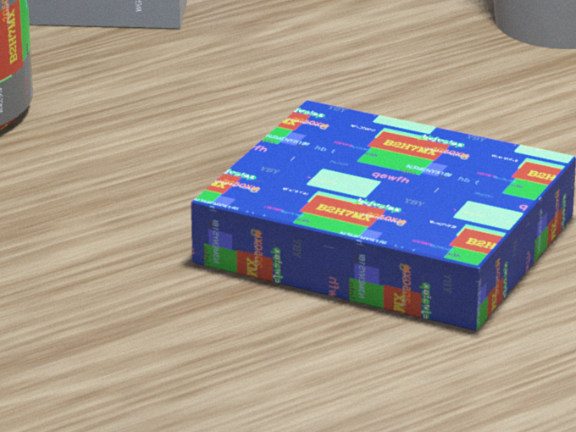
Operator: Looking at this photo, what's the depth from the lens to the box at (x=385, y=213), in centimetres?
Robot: 90 centimetres.
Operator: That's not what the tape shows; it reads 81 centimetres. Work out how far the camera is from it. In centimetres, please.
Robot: 81 centimetres.
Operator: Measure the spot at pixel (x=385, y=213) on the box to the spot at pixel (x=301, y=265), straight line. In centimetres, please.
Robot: 3 centimetres.
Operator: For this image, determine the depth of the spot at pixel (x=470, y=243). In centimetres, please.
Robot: 79 centimetres.
